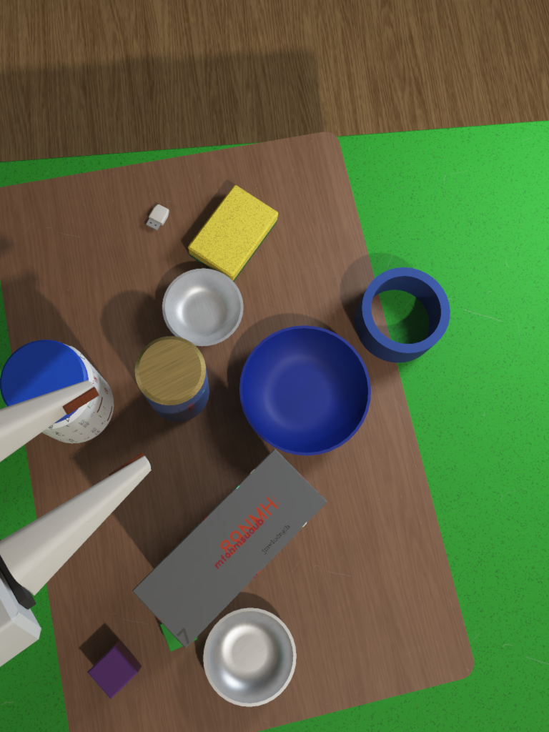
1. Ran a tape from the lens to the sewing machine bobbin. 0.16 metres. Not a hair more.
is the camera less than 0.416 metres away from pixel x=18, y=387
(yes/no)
no
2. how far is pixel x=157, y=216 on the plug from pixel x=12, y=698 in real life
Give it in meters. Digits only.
0.526
